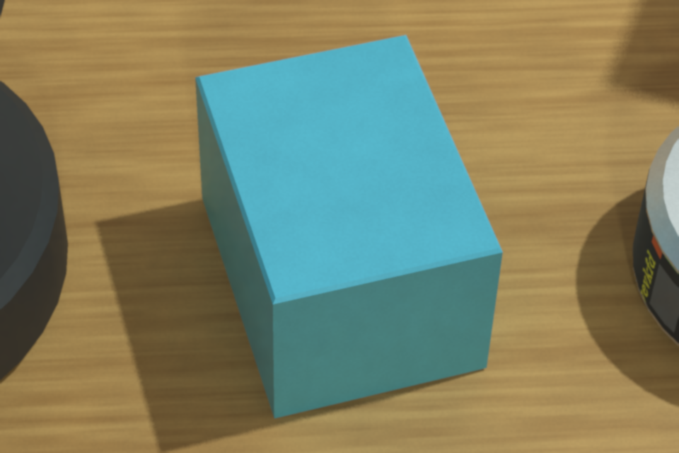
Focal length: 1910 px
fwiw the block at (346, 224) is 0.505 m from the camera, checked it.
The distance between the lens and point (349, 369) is 0.523 m.
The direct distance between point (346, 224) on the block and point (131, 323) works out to 0.082 m.
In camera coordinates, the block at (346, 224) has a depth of 0.505 m.
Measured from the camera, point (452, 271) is 0.501 m away.
